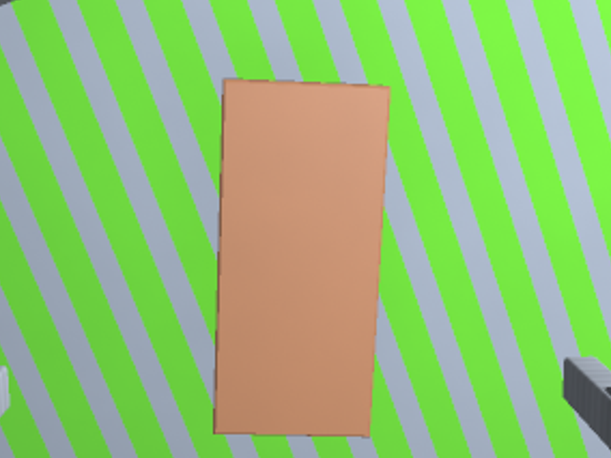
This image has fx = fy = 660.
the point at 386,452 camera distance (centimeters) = 31.2
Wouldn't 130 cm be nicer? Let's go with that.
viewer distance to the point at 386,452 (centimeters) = 31.2
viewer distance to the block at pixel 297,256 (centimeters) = 22.1
